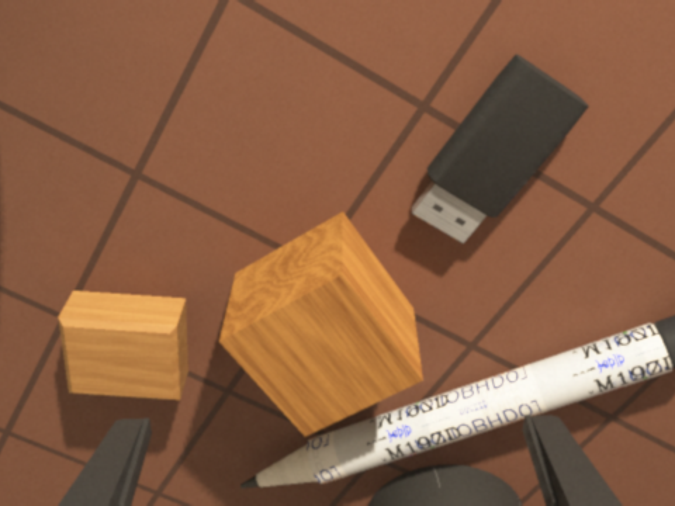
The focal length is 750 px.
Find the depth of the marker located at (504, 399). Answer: 7.3 inches
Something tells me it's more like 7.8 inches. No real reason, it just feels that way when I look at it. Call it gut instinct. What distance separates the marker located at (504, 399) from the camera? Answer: 7.3 inches
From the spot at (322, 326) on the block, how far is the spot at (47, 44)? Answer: 3.2 inches
